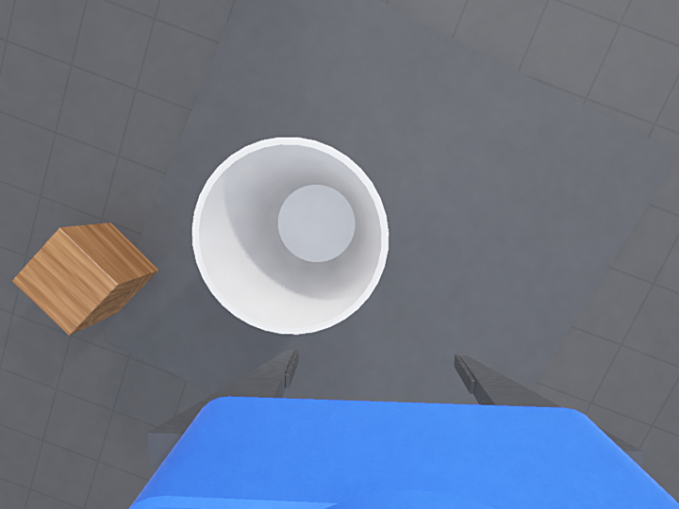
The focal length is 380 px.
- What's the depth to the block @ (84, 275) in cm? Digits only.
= 24.4
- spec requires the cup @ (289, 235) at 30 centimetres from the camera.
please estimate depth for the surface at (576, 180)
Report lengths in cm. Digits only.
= 26.8
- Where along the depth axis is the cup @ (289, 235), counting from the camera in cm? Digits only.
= 28.1
